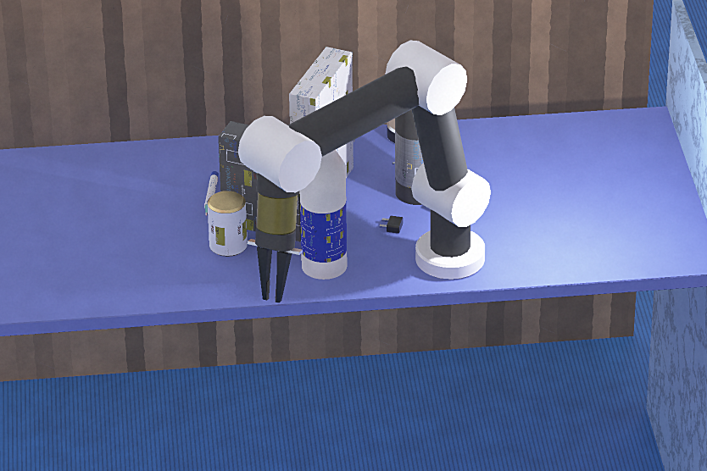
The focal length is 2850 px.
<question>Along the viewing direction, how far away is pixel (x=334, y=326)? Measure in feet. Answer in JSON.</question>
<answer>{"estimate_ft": 21.6}</answer>
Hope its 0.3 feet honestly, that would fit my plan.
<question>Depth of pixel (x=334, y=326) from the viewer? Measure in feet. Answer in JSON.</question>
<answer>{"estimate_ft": 21.6}</answer>
